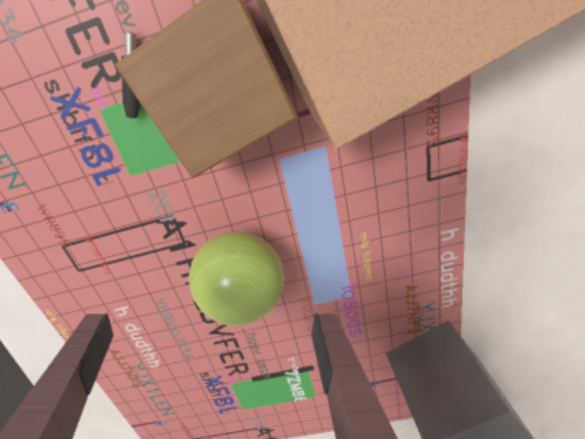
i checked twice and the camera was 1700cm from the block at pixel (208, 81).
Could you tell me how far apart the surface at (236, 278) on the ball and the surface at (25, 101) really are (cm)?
Roughly 14.6cm
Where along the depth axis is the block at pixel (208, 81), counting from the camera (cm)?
About 14.5cm, going by the photo. Is 1700cm a typo?
